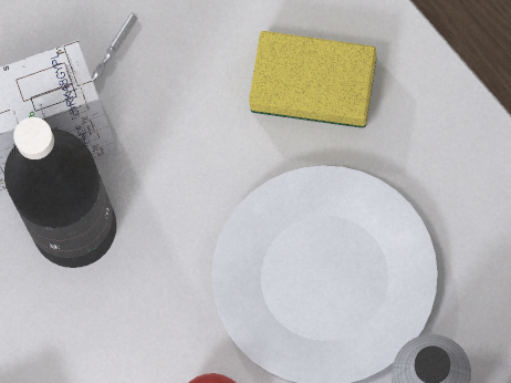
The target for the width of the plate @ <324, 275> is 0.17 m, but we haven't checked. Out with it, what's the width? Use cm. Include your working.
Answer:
Depth ≈ 247.3 cm
Edges: (242, 200), (401, 346)
Apparent size = √((401 - 242)² + (346 - 200)²) = 216 px
Focal length ≈ 2800 px
Physical size = depth × apparent size / focal length = 247.3 × 216 / 2800 = 19.1 cm
